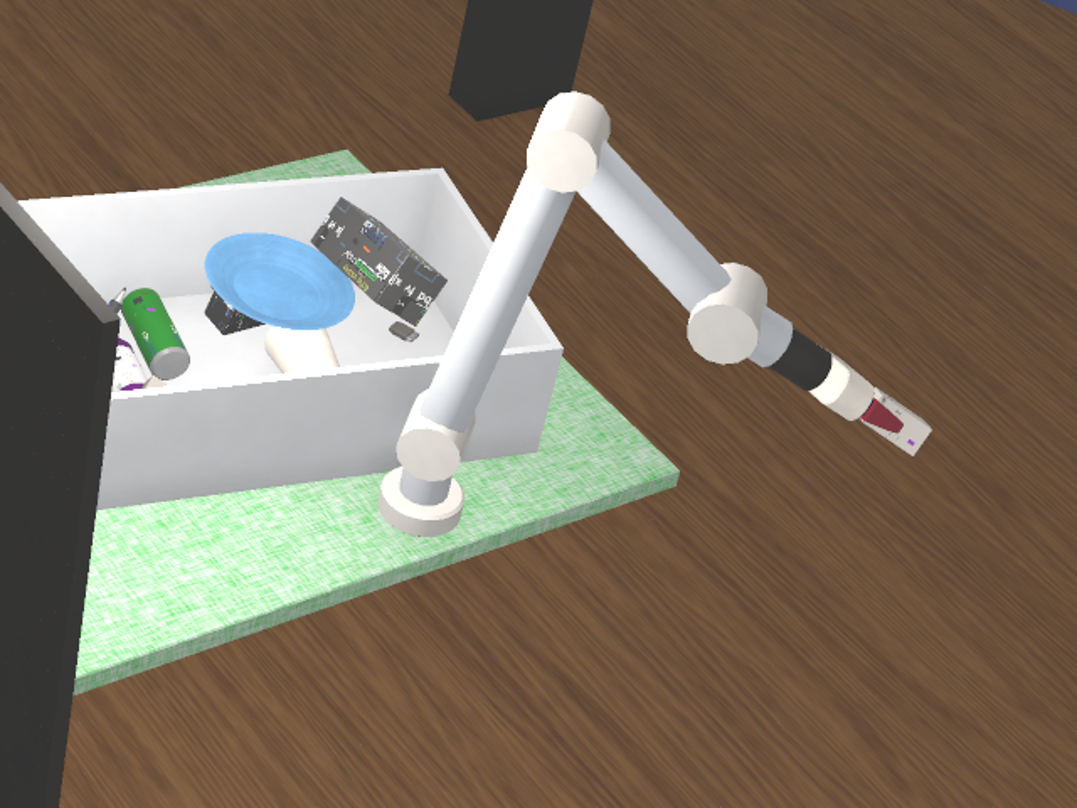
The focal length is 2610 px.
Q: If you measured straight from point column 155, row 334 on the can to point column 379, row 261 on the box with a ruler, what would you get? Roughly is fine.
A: Close to 30 centimetres.
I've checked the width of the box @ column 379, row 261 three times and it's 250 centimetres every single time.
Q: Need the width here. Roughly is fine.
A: I think there's been a mix-up: it looks like 8 centimetres, not 250 centimetres.
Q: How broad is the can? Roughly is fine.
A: Maybe 5 centimetres.
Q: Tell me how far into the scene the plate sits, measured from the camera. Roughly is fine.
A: Looks like 332 centimetres.
